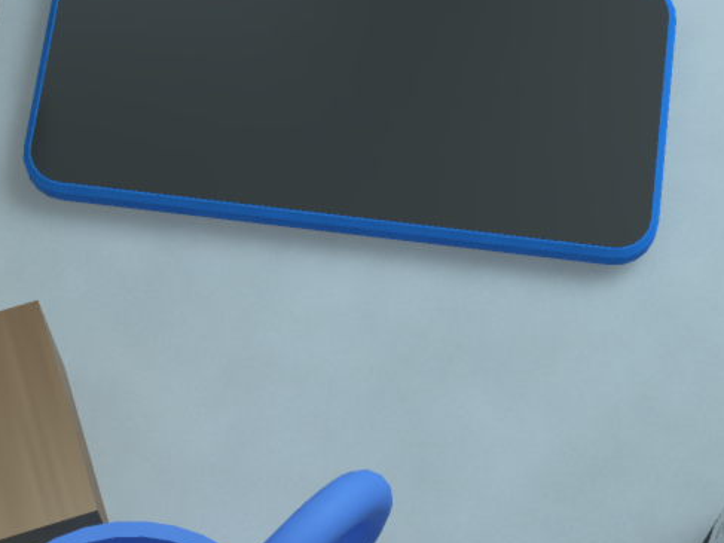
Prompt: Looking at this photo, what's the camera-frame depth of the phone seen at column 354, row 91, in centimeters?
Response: 55 cm

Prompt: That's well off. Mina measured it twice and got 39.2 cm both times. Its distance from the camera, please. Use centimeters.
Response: 39.2 cm

